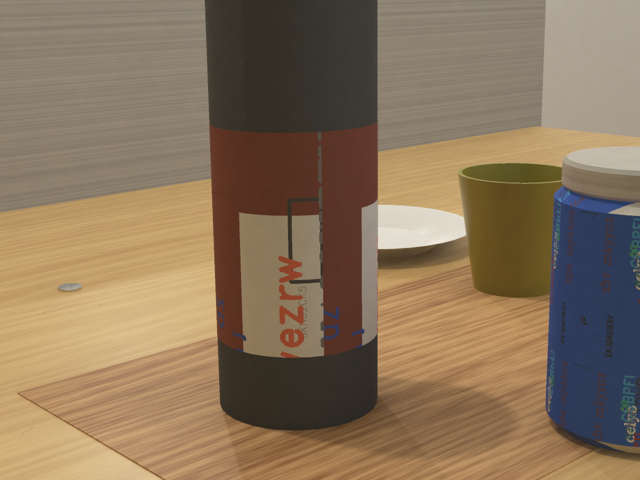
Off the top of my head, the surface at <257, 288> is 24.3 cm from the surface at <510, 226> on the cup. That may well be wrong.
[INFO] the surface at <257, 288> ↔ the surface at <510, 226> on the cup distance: 27.6 cm
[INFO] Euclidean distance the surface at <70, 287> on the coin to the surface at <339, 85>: 37.4 cm
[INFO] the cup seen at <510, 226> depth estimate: 74.9 cm
